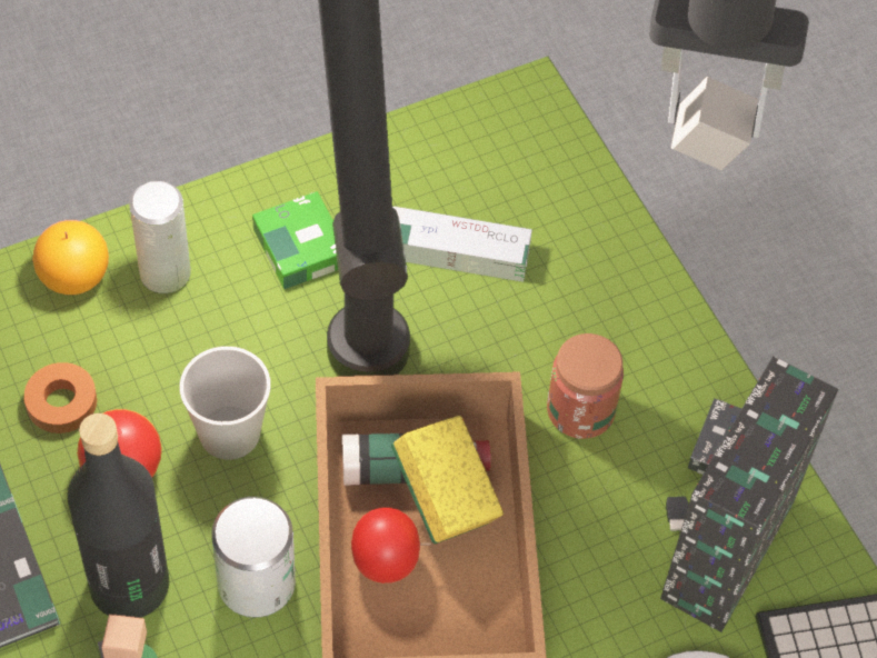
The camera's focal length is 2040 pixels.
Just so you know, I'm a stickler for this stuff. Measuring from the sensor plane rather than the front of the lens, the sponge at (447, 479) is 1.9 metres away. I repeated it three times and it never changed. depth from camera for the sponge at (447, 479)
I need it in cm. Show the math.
Depth ≈ 190.0 cm, as given
There's nothing to calculate: the depth is 190.0 cm.
